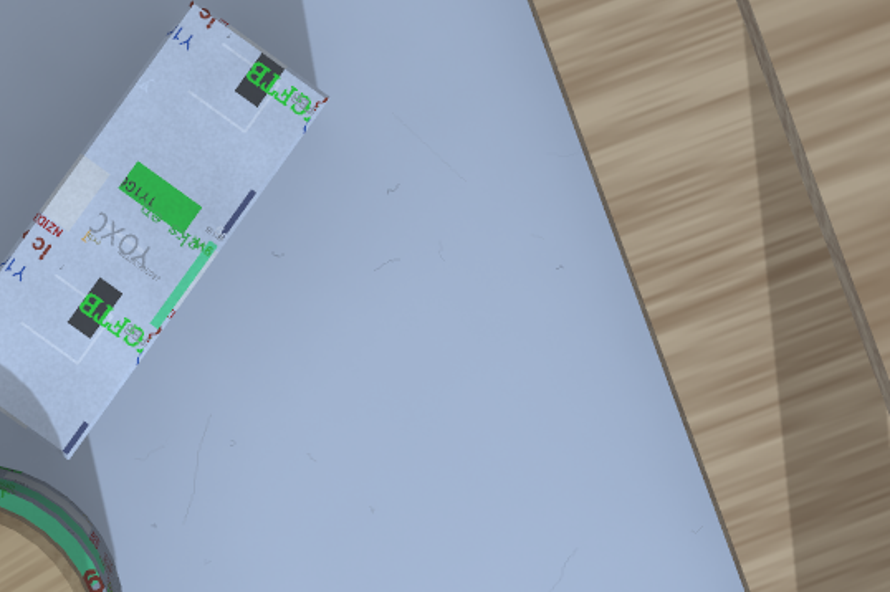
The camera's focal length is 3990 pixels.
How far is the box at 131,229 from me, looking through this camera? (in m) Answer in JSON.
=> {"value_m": 0.778}
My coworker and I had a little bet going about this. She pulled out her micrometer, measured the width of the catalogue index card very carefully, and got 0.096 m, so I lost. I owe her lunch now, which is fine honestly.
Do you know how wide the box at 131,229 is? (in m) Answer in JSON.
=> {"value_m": 0.033}
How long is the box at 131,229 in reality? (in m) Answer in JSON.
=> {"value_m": 0.087}
